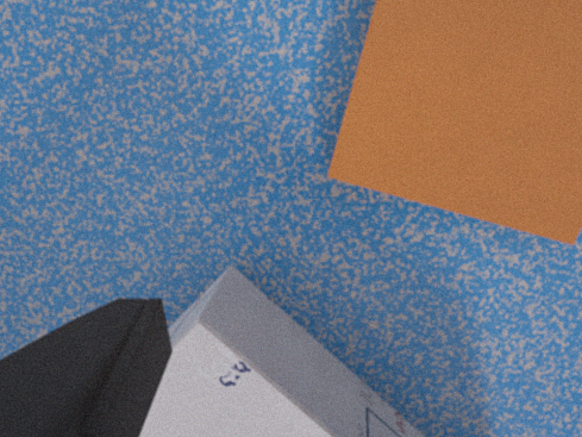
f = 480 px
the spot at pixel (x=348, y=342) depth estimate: 14.9 centimetres
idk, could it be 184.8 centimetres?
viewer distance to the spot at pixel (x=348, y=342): 14.9 centimetres
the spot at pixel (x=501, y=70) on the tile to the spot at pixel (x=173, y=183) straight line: 9.2 centimetres
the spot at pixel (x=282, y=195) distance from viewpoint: 13.7 centimetres
